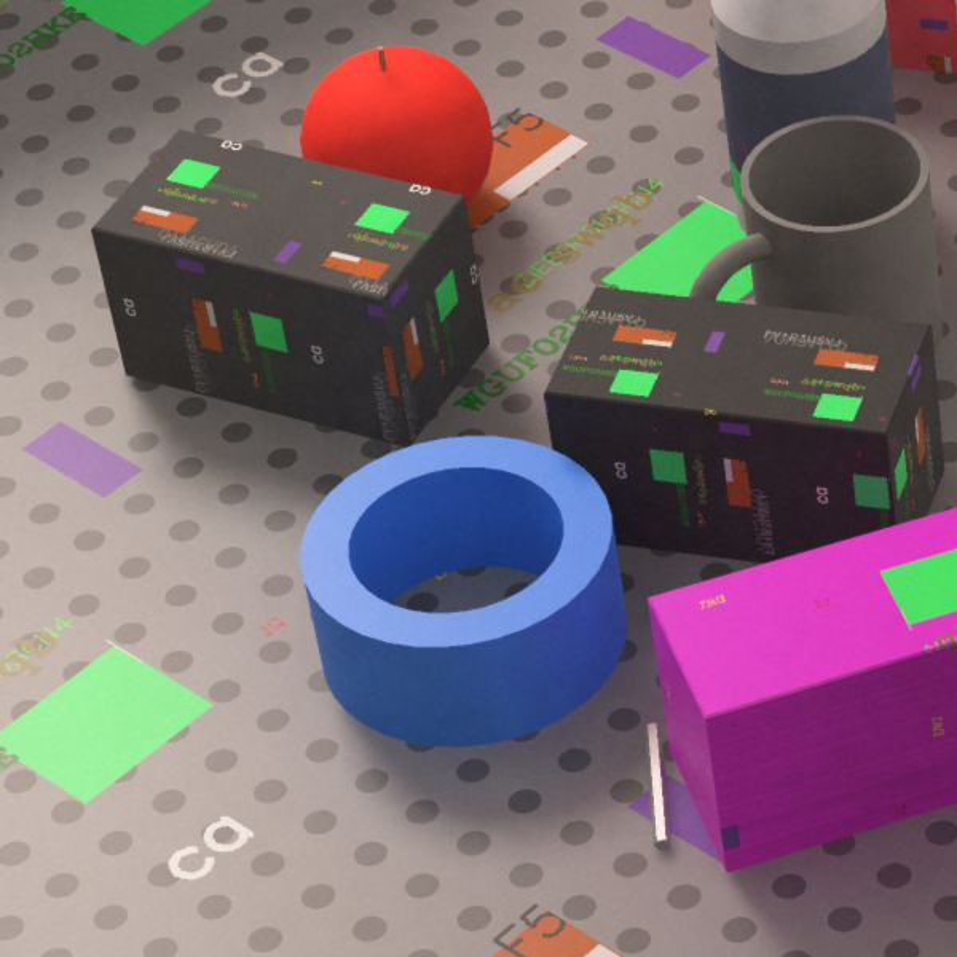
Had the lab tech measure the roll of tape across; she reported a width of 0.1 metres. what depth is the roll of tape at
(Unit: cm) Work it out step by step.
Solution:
Physical span: about 10.0 cm, as given
Opposite edges: (313, 624), (617, 558)
Span in pixels = sqrt((617 - 313)^2 + (624 - 558)^2) = 311 px
Focal length: about 4790 px
Distance = focal length * physical span / span in pixels = 4790 * 10.0 / 311 = 154.0 cm
